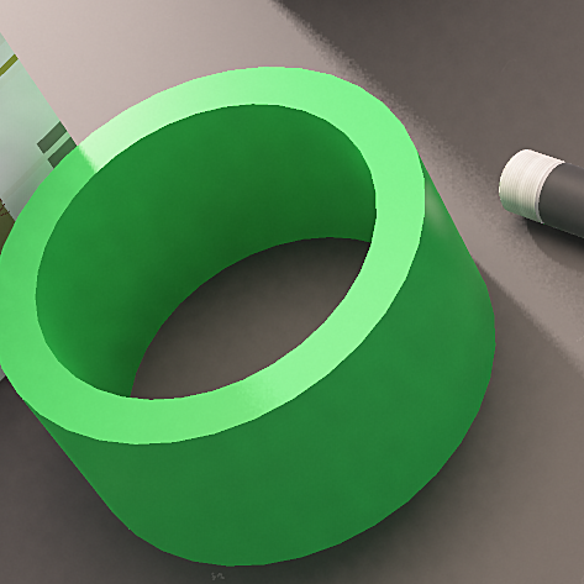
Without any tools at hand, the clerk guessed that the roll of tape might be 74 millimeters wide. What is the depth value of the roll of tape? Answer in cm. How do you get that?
Actual size ~ 9.3 cm
Edge pixels: (45, 426), (449, 212)
Size in pixels = sqrt((449 - 45)**2 + (426 - 212)**2) = 457 px
Focal length ~ 2510 px
Distance = focal length * actual size / size in pixels = 2510 * 9.3 / 457 = 51.1 cm
